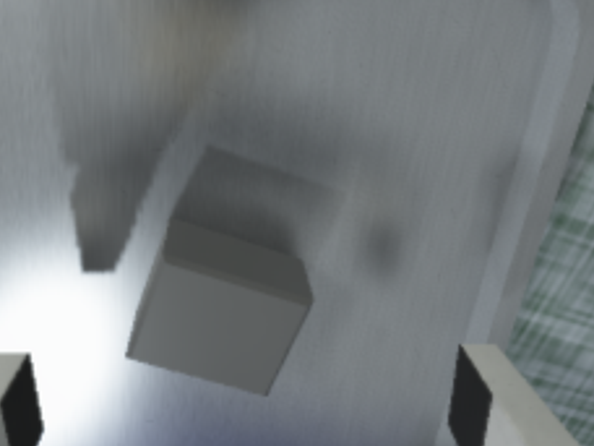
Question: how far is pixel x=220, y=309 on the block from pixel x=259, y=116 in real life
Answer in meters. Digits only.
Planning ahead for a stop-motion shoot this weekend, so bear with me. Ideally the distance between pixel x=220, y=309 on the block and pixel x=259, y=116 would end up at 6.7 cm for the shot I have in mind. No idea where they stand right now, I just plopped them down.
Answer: 0.05

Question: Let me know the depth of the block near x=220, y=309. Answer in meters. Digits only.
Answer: 0.134

